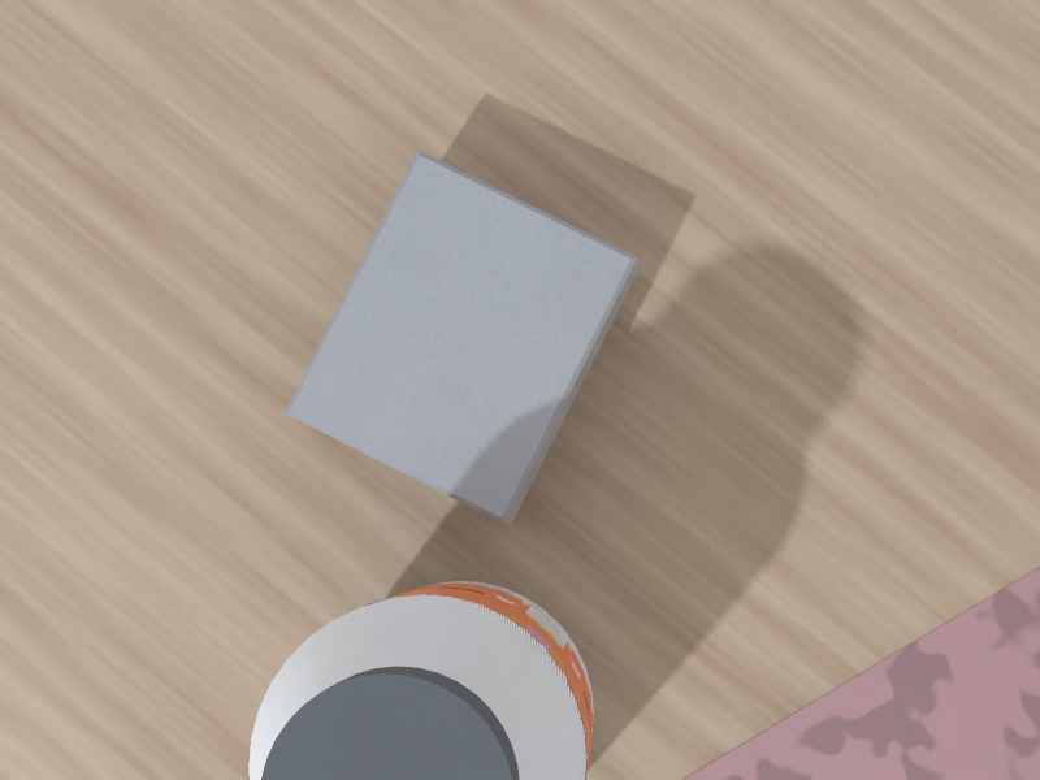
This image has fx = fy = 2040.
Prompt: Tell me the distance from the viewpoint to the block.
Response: It's roughly 0.331m from the lens.

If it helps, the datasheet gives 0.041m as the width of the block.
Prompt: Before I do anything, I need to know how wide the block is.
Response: 0.041m

